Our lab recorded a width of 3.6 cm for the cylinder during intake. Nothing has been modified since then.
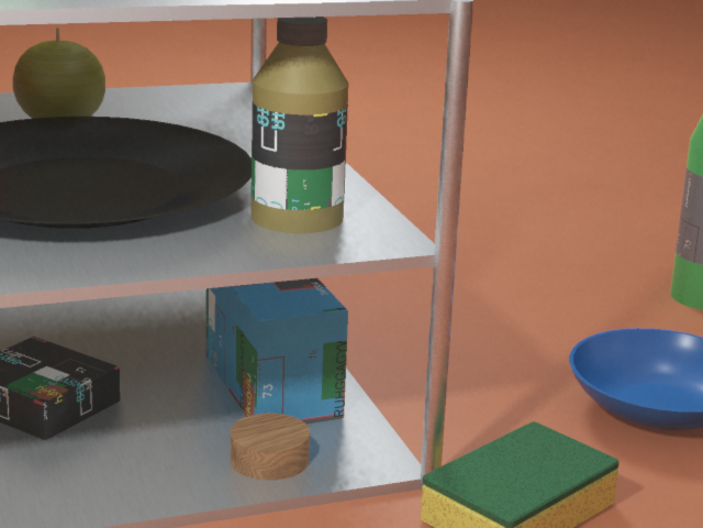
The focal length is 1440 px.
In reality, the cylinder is 3.6 cm wide.
